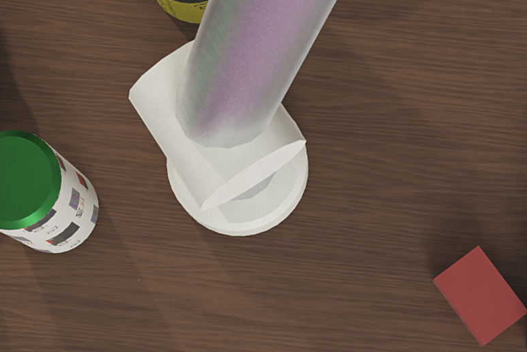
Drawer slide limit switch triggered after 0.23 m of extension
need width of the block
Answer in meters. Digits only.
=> 0.034
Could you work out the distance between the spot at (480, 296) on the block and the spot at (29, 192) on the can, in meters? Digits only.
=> 0.272
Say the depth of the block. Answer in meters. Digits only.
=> 0.95
